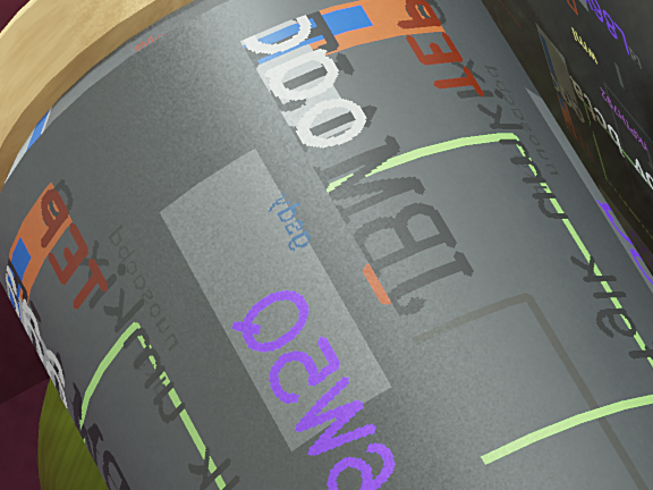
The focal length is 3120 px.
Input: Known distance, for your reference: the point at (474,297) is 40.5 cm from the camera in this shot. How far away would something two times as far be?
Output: 81 cm
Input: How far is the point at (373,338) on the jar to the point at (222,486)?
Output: approximately 2.8 cm
